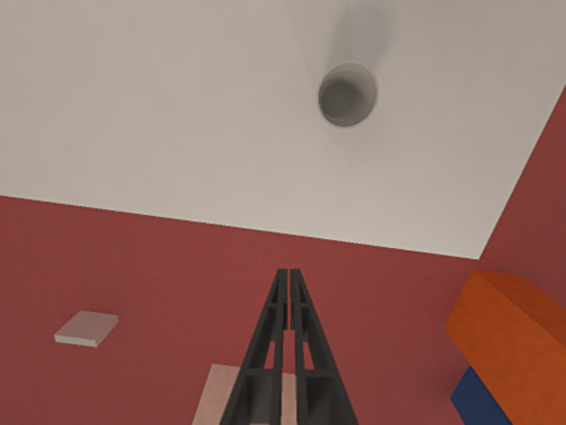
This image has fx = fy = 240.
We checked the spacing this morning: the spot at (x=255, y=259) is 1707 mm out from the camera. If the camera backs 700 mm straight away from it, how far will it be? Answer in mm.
2407 mm
